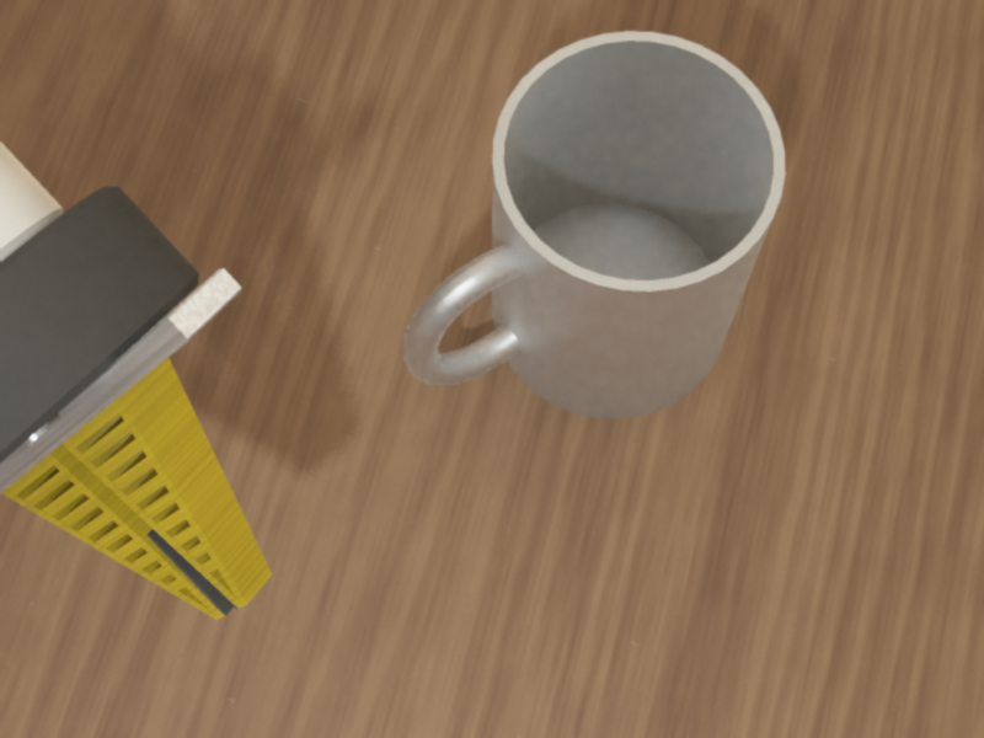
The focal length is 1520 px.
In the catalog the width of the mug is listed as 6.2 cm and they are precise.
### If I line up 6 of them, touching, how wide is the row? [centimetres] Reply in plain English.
That would be 37.2 cm.

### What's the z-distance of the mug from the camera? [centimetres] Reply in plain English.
That's 40.2 cm.

